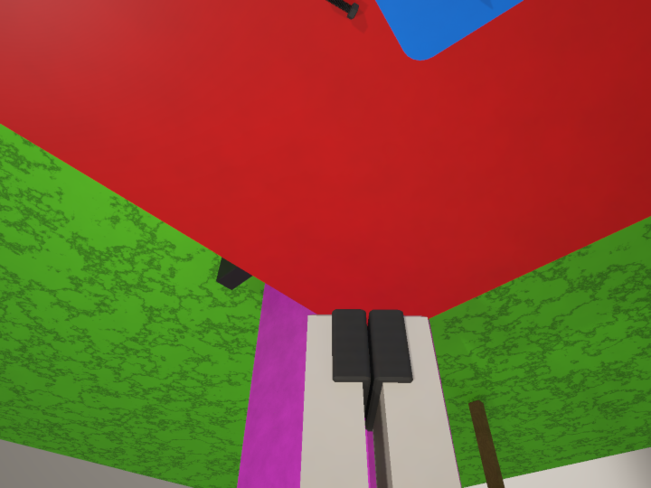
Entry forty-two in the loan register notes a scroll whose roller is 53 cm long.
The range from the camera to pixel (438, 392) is 8 cm.
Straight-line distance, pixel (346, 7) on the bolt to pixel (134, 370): 269 cm.
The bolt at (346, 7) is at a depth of 29 cm.
